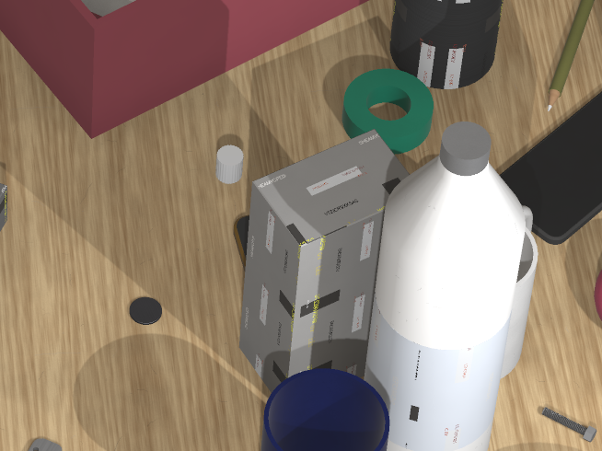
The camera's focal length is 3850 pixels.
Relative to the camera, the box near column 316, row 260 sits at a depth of 8.1 feet.
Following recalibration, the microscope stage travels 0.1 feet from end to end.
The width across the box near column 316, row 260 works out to 0.3 feet.
